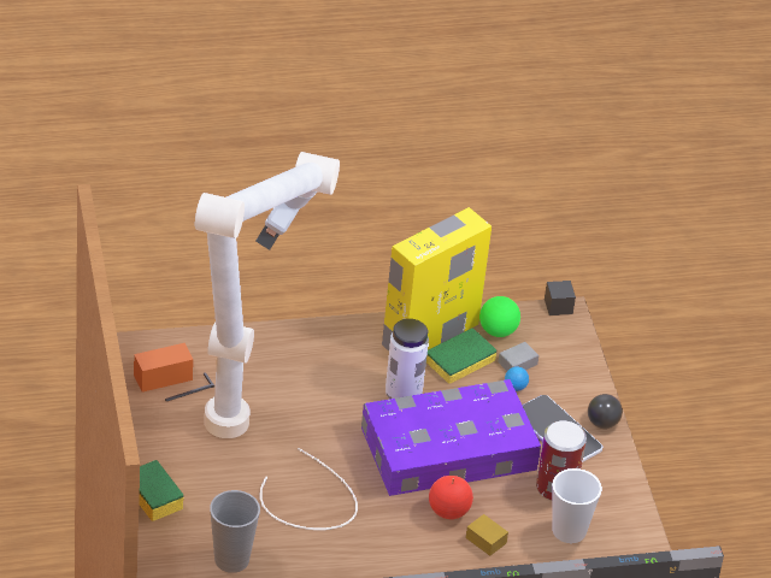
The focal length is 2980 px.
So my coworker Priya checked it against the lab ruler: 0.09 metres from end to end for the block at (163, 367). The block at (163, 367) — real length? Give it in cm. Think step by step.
True span = 9.0 cm (given)
No estimate is needed, so the answer is 9.0 cm.
